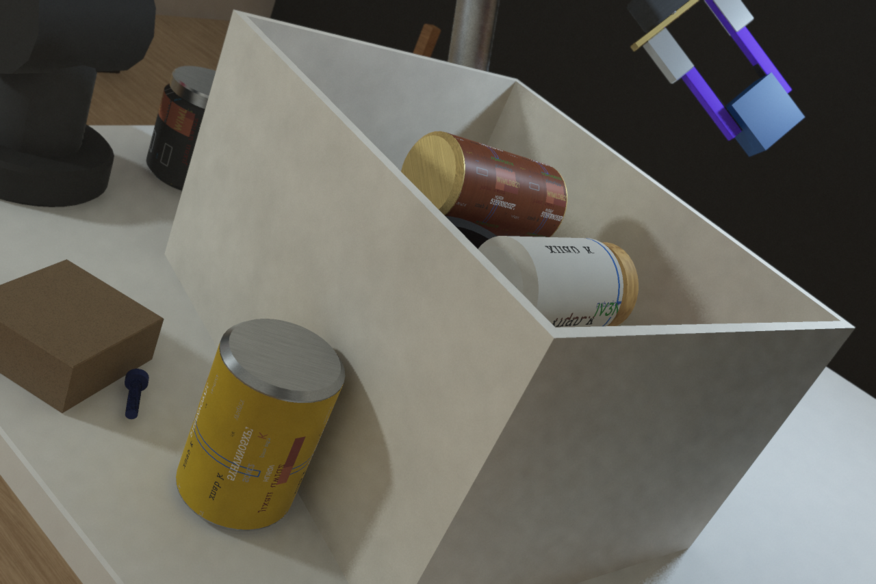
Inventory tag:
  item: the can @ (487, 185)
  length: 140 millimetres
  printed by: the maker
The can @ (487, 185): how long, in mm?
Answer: 140 millimetres.
